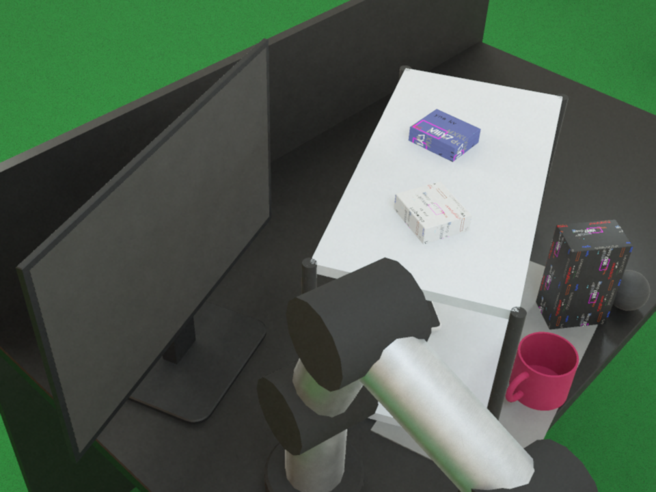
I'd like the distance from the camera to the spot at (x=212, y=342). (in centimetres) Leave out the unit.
132.9
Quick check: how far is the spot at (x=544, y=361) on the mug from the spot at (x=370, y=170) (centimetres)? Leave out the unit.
40.2
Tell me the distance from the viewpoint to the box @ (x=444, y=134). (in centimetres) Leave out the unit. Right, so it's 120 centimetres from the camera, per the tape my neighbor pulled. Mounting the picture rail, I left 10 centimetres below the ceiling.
120
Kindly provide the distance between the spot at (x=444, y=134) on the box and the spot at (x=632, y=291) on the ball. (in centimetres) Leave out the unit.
39.7
